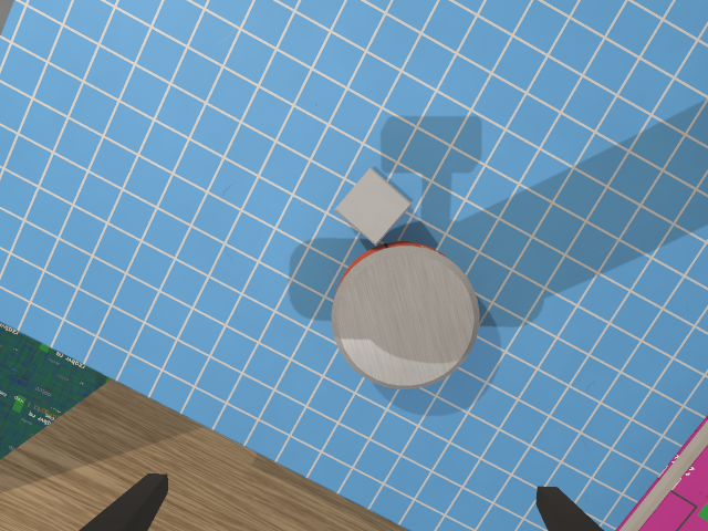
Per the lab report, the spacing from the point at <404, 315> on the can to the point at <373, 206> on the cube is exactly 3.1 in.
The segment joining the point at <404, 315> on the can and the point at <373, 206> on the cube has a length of 3.1 in.
